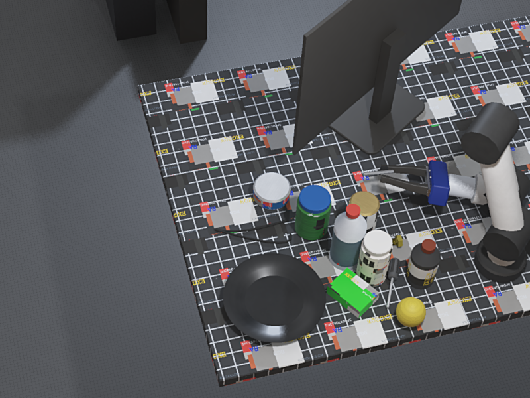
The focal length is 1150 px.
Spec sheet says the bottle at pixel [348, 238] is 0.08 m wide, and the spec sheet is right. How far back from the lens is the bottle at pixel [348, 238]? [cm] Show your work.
Physical size ≈ 8.0 cm, as given
Opposite edges: (332, 234), (362, 240)
Size in pixels = √((362 - 332)² + (240 - 234)²) = 31 px
Depth = focal length × physical size / size in pixels = 1150 × 8.0 / 31 = 296.8 cm
